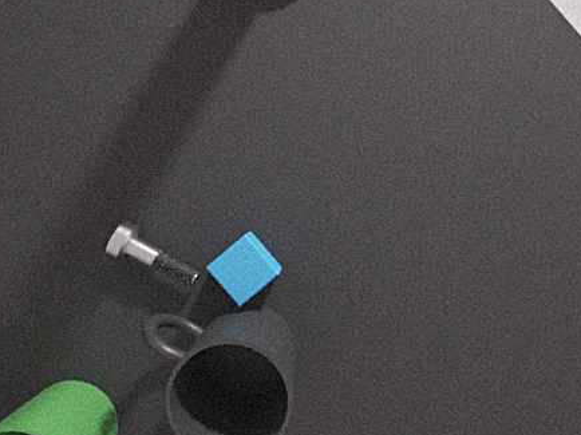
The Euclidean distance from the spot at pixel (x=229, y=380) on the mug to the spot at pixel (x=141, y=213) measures 155 mm.
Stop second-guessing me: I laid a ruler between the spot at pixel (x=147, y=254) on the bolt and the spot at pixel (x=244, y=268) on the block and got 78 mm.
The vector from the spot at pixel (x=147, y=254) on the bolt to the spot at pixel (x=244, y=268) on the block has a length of 78 mm.
